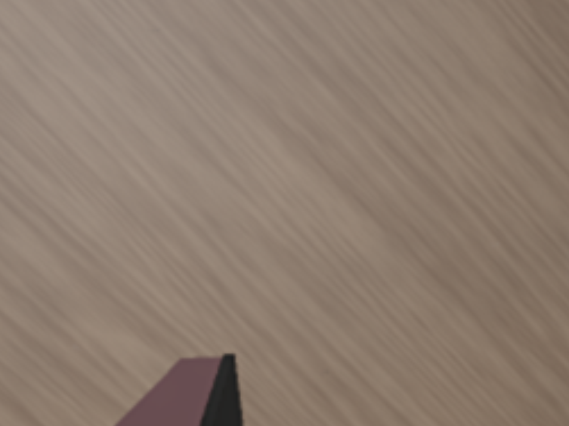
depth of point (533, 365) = 397mm.
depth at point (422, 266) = 388mm.
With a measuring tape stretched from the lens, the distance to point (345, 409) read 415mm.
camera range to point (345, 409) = 415mm.
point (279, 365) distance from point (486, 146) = 103mm.
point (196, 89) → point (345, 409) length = 119mm.
